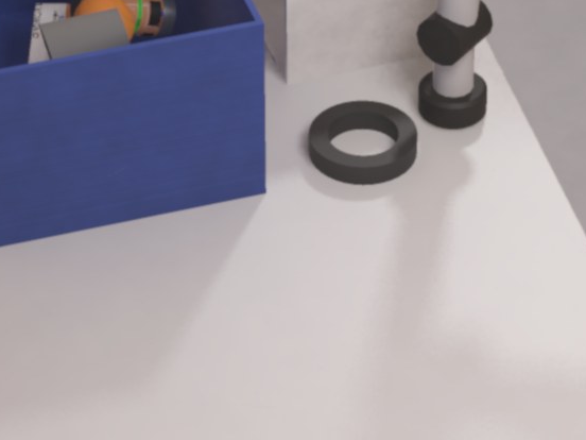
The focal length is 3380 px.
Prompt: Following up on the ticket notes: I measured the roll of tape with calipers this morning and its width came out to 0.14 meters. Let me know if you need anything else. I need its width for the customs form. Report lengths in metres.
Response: 0.14 meters

